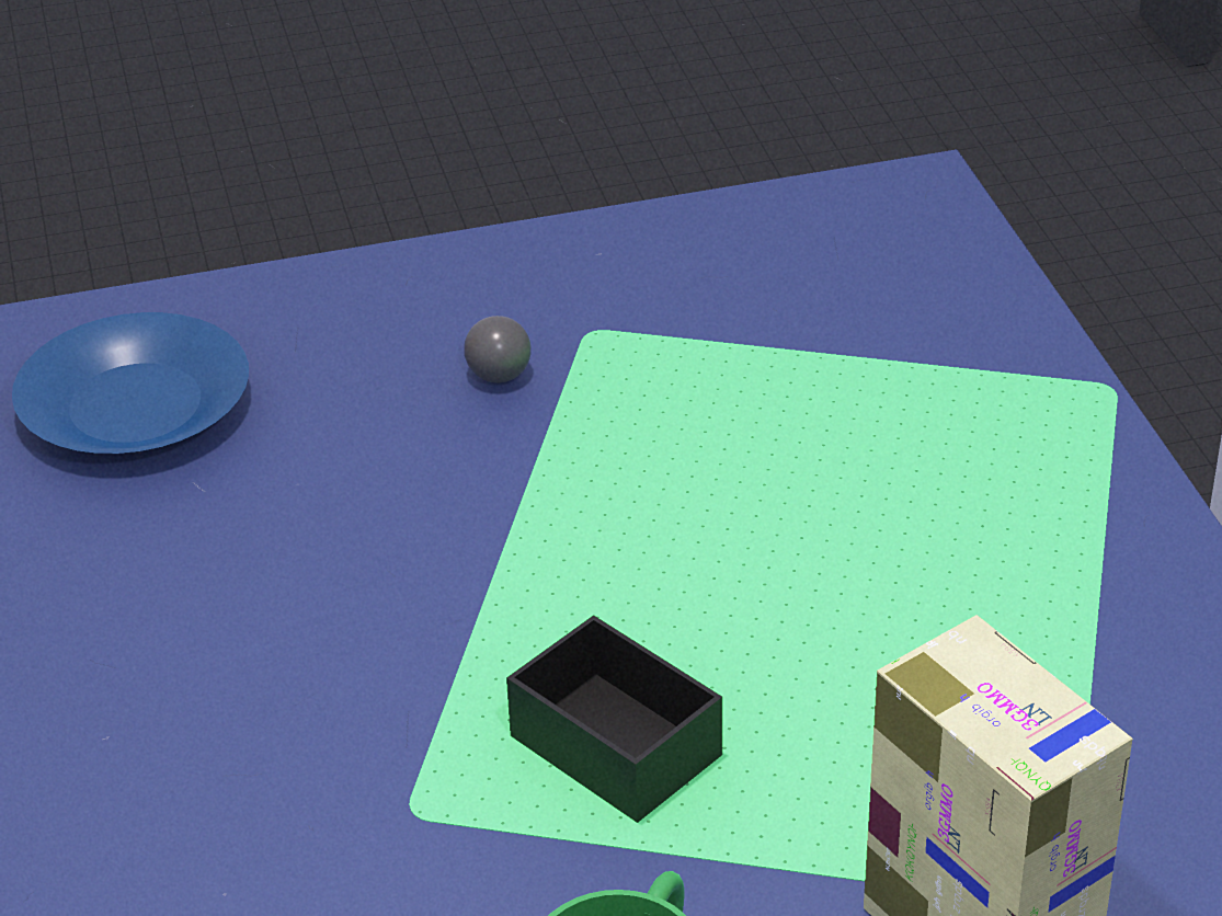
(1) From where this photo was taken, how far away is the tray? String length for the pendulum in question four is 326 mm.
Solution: 1368 mm
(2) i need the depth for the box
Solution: 1122 mm
